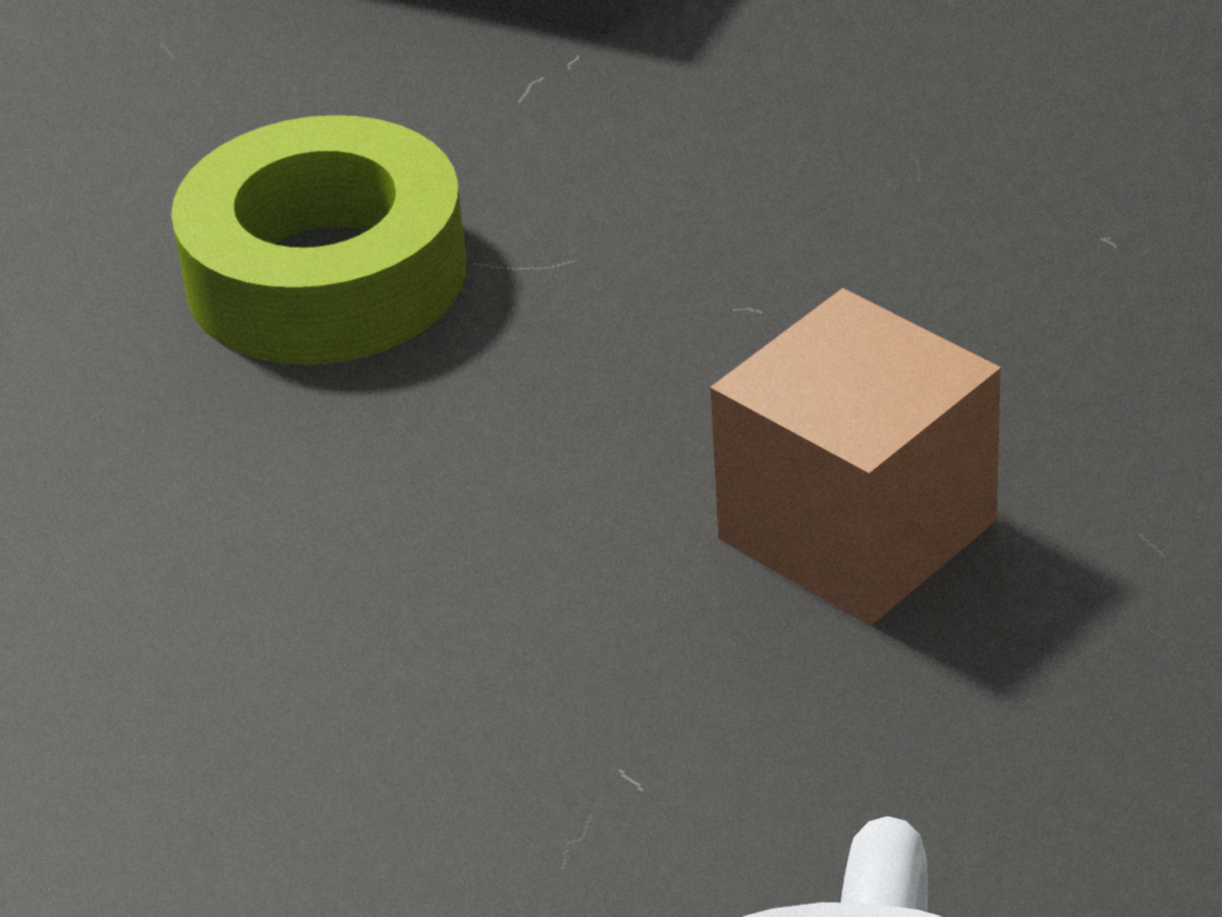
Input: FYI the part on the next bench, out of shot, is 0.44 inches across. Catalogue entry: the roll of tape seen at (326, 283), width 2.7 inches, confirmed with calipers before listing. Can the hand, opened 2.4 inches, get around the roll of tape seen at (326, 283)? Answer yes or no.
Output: No
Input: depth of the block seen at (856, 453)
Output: The depth is 26.5 inches.
